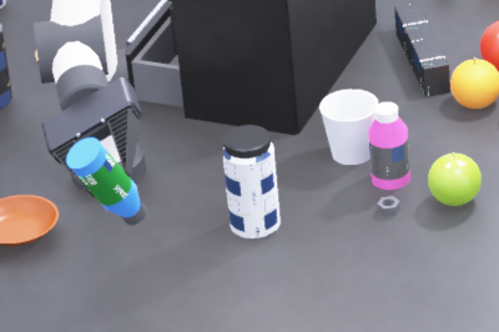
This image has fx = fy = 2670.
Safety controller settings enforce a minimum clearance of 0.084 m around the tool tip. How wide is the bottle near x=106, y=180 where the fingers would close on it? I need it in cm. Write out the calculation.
Depth ≈ 308.2 cm
Opposite edges: (93, 195), (123, 169)
Span in pixels = sqrt((123 - 93)^2 + (195 - 169)^2) = 40 px
Real span = depth * span in pixels / focal length = 308.2 * 40 / 2670 = 4.6 cm
